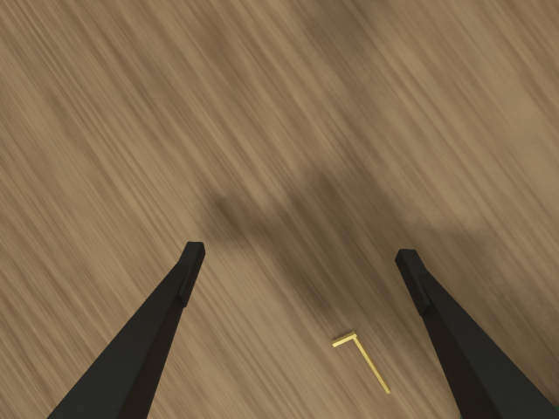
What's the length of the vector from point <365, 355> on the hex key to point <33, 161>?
Around 29.7 cm.

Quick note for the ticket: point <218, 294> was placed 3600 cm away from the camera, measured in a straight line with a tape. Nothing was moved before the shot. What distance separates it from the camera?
Roughly 18.7 cm. The 3600 cm figure must have the wrong number or unit.

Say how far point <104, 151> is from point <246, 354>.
Around 18.9 cm.

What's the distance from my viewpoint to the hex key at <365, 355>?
Around 16.6 cm.

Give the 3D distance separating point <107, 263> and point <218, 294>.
Around 9.7 cm.

